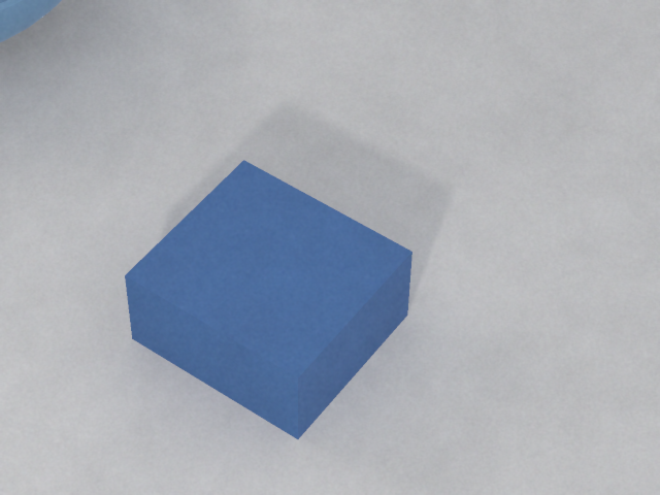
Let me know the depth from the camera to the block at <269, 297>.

50 cm.

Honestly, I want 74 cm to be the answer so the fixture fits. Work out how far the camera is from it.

50 cm.

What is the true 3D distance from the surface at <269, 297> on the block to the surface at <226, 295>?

1.2 cm.

